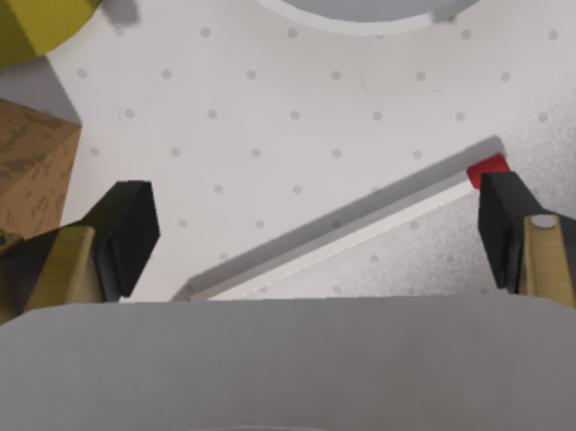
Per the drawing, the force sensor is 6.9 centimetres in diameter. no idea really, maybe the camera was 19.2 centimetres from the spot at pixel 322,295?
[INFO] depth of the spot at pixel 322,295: 21.7 centimetres
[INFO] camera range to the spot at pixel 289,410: 7.3 centimetres
